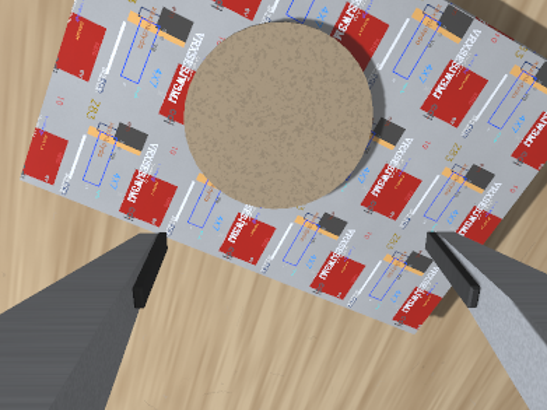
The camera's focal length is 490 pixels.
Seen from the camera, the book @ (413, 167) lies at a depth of 247 mm.
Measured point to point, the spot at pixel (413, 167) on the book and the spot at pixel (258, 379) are 169 mm apart.
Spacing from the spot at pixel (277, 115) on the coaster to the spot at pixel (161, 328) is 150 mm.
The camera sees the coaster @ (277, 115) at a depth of 227 mm.
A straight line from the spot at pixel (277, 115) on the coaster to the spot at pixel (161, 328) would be 150 mm long.
